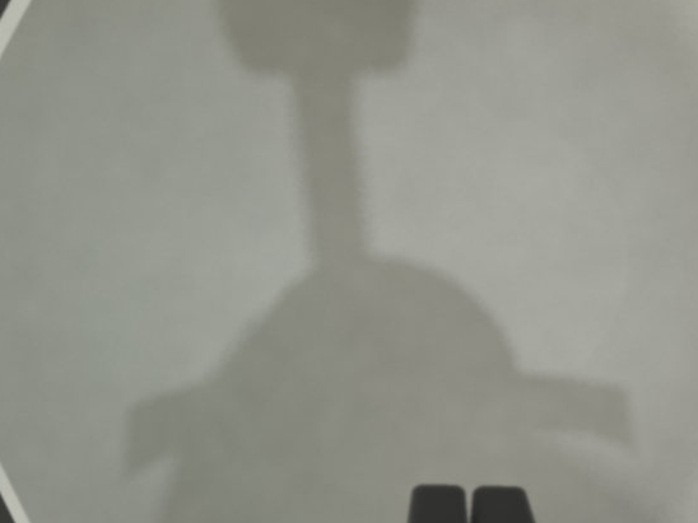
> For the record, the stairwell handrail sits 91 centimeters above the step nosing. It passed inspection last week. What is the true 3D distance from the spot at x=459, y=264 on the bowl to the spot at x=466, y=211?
1.4 centimeters
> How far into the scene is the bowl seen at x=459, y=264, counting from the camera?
19.8 centimeters
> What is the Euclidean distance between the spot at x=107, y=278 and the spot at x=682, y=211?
13.3 centimeters
